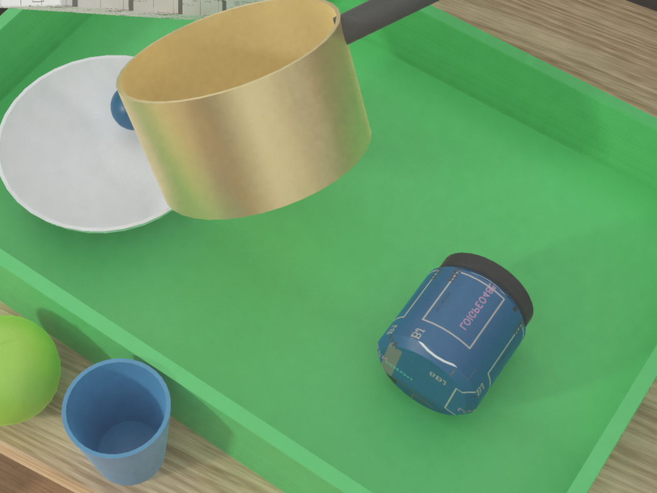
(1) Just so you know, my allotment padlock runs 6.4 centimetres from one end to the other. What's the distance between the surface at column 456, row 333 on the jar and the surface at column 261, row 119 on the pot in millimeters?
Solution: 201 millimeters.
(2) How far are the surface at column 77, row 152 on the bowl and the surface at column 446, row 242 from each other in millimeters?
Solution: 320 millimeters.
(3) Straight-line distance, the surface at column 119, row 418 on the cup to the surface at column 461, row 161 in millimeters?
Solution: 360 millimeters.
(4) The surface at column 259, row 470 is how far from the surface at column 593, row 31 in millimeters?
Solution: 522 millimeters.
